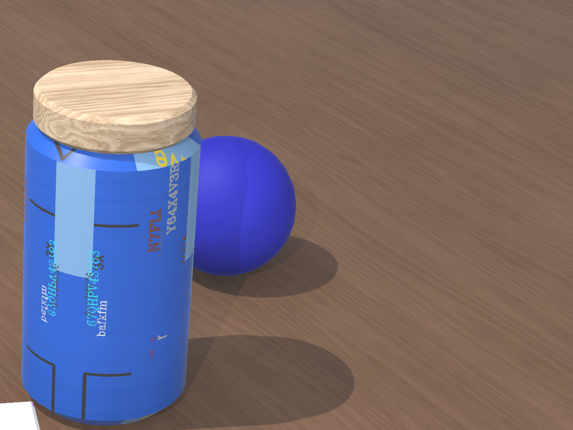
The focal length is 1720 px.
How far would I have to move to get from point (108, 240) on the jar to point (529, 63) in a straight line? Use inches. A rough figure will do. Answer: Estimated: 21 inches.
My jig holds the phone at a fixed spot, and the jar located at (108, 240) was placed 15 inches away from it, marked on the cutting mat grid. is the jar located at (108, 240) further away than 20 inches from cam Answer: no
